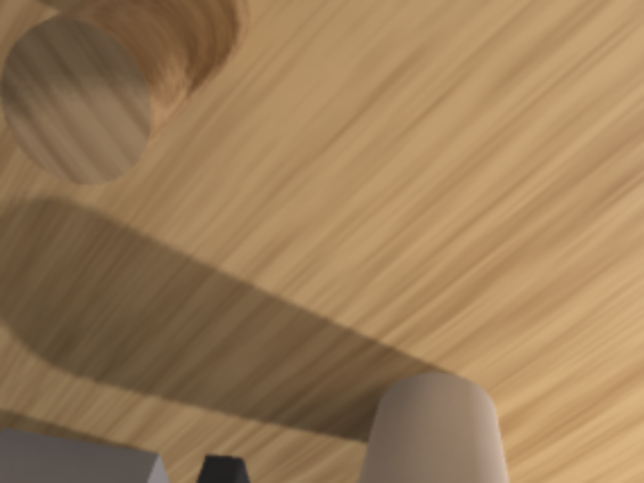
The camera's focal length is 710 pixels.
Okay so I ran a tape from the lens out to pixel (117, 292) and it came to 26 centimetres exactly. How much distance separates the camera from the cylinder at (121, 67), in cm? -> Depth: 13.2 centimetres.
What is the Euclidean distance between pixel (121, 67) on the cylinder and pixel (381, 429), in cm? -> I get 15.8 centimetres.
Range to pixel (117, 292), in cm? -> The answer is 26 centimetres.
